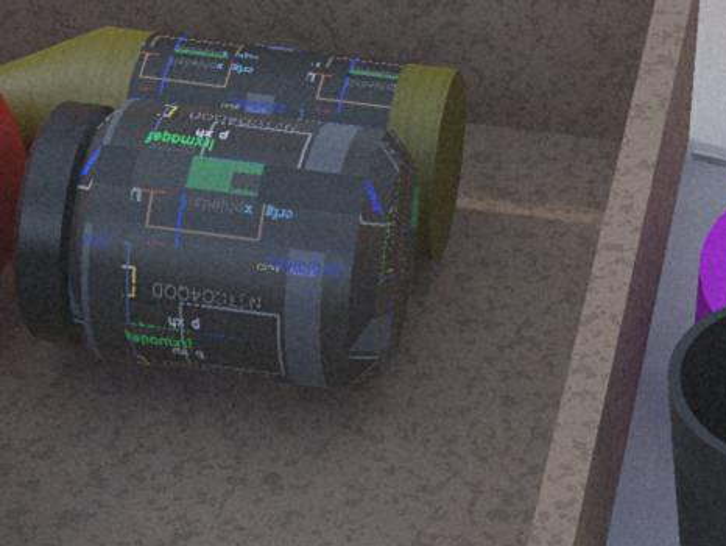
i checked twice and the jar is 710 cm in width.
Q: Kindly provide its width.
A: Roughly 7 cm. The 710 cm figure must have the wrong number or unit.
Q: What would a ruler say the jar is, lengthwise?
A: 10.9 cm
